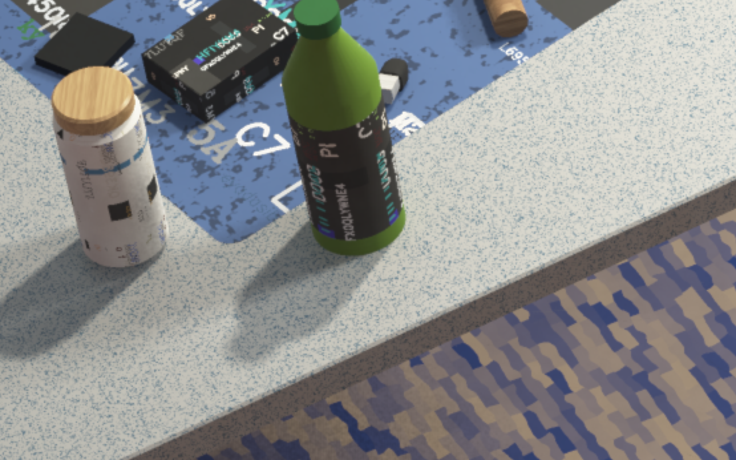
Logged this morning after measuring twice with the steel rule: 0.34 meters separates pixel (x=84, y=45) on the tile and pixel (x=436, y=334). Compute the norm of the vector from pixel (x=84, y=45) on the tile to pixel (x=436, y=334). 0.34 meters
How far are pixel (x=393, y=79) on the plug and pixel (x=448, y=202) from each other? About 0.1 meters
